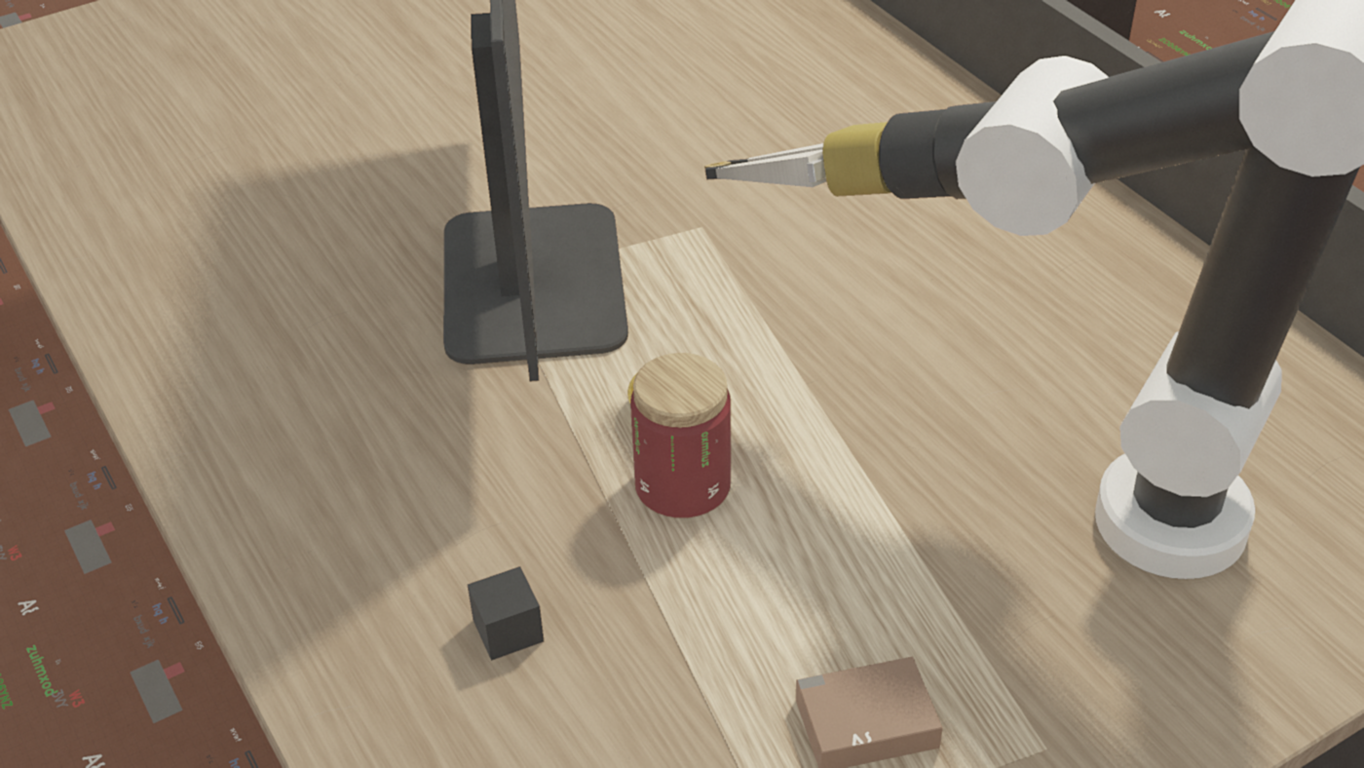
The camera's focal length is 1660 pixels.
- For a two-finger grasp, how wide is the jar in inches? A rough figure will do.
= 3
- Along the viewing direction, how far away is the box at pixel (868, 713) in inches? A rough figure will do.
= 47
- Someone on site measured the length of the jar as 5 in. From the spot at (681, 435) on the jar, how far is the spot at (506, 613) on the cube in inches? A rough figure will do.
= 7
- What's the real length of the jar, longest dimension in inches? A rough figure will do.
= 5
